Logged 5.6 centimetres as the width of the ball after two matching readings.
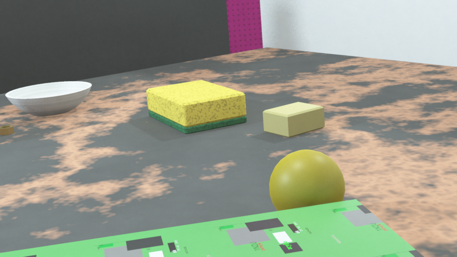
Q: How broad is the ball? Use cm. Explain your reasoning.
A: True span = 5.6 cm, as given
No estimate is needed, so the answer is 5.6 cm.
